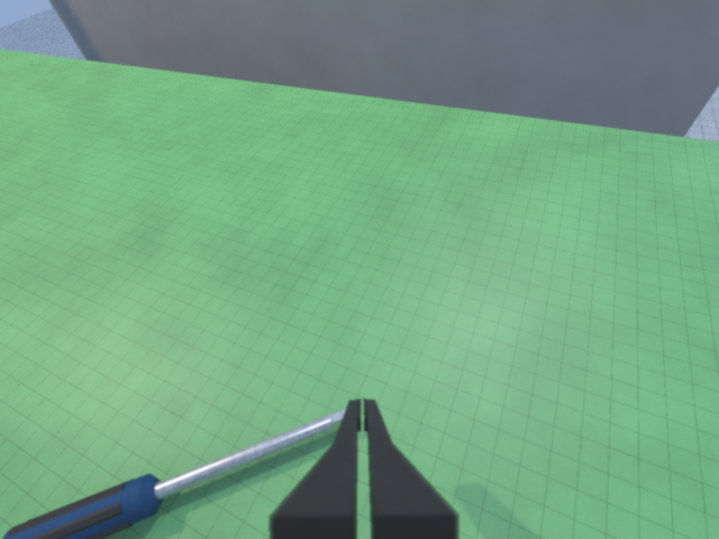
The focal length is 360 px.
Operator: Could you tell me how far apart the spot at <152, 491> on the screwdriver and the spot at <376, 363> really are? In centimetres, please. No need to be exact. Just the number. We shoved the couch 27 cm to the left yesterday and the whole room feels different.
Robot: 11
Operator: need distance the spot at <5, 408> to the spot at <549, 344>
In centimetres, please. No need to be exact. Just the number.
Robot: 28
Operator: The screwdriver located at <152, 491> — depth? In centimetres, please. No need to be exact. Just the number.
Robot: 14
